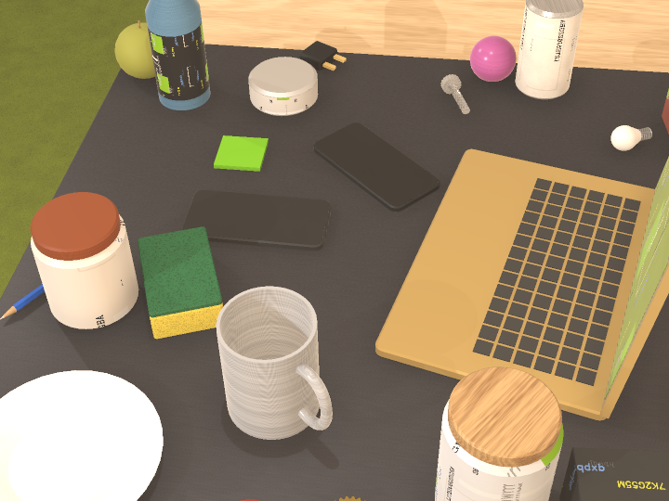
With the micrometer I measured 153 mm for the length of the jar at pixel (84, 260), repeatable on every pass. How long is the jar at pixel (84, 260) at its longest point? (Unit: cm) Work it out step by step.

Actual size ≈ 15.3 cm (your figure)
No estimate is needed, so the answer is 15.3 cm.
